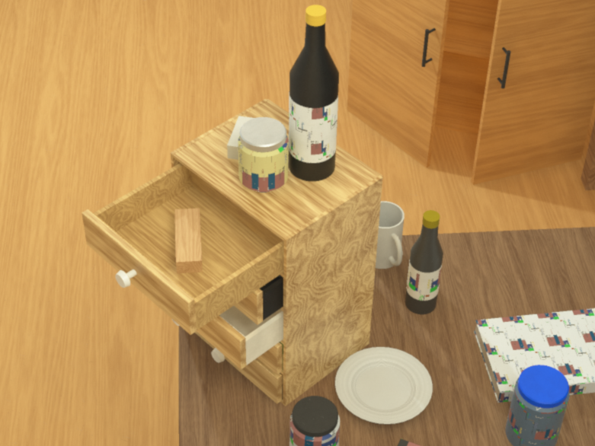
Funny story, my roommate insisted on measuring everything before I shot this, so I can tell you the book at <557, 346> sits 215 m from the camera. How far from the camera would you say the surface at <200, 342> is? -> 218 cm.
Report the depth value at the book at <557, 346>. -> Roughly 215 cm. The 215 m figure must have the wrong number or unit.
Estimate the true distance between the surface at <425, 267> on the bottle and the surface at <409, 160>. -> 149 cm
